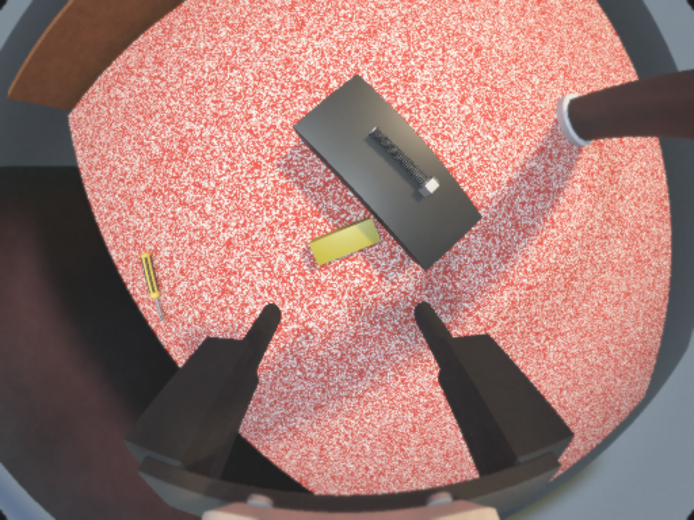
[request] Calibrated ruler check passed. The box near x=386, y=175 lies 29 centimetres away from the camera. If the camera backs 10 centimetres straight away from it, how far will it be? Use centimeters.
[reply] 39 centimetres
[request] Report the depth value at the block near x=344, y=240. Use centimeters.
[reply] 34.7 centimetres
